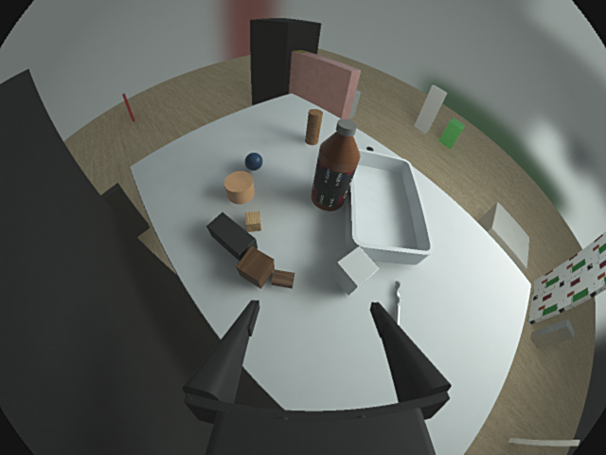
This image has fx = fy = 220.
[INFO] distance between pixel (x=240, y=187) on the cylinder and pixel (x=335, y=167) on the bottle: 7 inches
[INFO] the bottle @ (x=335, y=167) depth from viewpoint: 12.8 inches
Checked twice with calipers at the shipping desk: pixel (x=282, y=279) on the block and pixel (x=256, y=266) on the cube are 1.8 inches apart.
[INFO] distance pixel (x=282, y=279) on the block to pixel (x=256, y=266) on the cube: 1.8 inches
